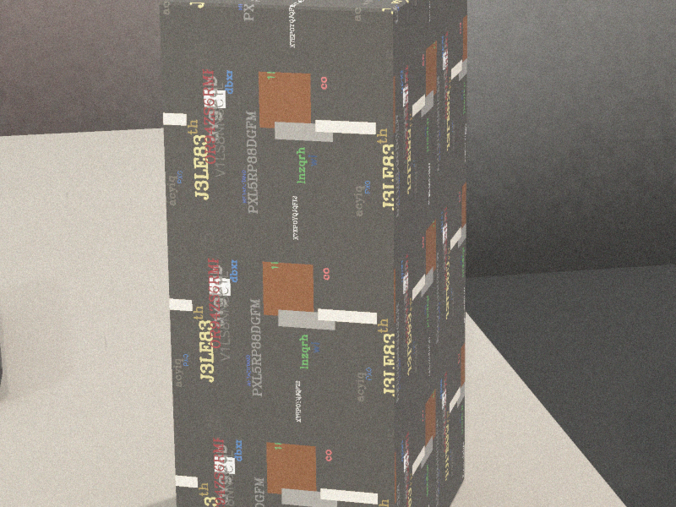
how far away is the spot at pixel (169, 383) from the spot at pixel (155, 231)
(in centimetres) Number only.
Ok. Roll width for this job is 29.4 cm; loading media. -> 21.6
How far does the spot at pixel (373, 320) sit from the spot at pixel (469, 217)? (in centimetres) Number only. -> 308.8
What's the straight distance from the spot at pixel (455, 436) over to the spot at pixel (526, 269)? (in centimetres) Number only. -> 304.3
